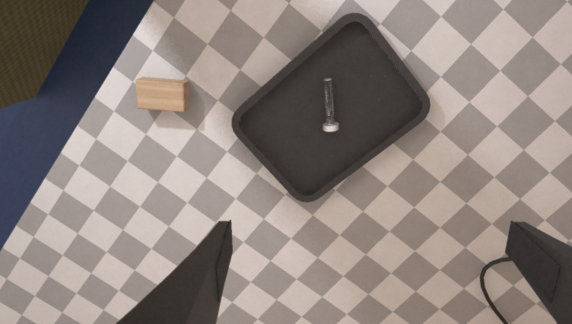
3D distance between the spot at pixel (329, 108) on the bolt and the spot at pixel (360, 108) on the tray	3 cm
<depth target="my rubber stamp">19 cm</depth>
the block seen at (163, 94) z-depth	40 cm
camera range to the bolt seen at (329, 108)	40 cm
